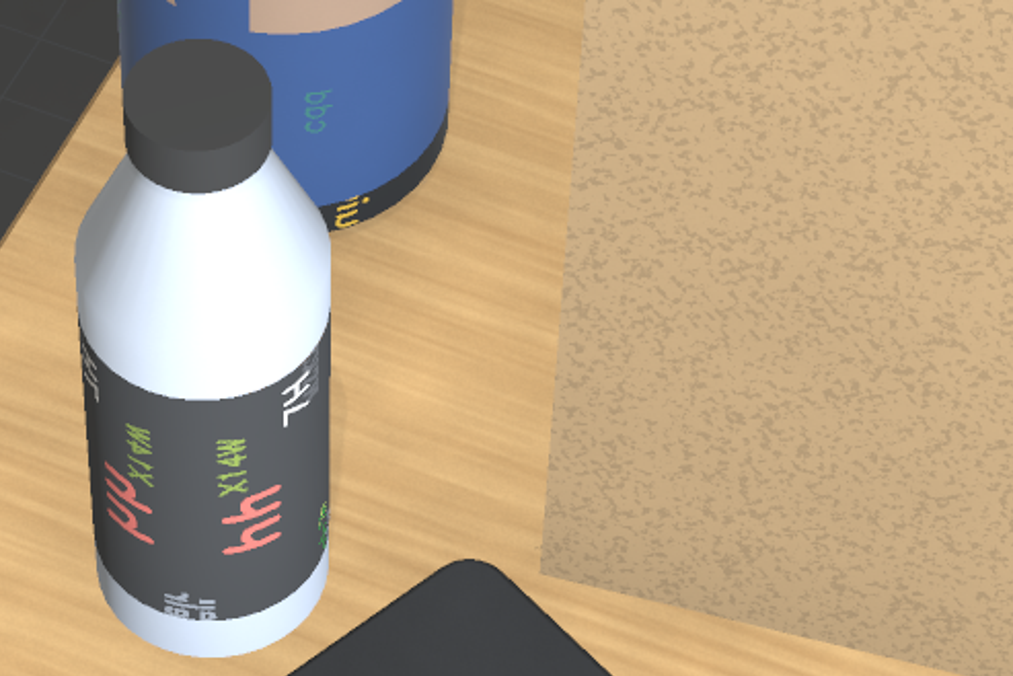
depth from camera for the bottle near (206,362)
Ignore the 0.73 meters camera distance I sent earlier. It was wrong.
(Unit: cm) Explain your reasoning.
Real span ≈ 5.3 cm
Edges: (81, 348), (329, 348)
Span in the image = 329 − 81 = 248 px
Focal length ≈ 4120 px
Distance from the camera = focal length × real span / span in the image = 4120 × 5.3 / 248 = 88.0 cm
